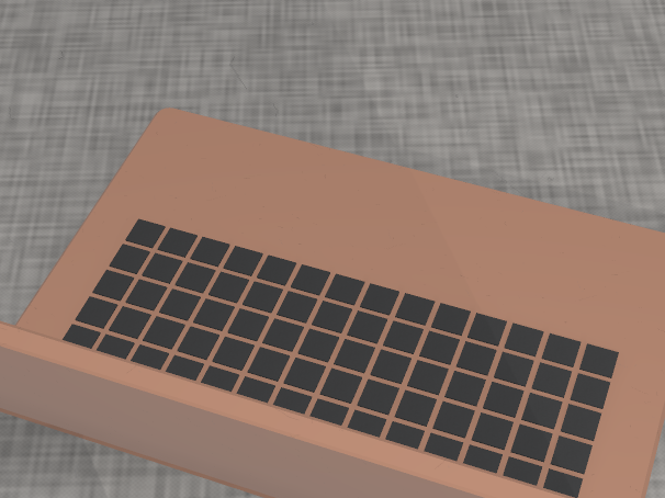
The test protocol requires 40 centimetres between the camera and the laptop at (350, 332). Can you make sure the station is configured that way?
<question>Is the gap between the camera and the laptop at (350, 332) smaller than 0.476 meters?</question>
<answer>no</answer>
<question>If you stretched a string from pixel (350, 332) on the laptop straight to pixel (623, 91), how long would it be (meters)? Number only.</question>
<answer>0.252</answer>
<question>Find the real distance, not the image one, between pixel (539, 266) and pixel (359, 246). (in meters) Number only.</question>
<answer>0.095</answer>
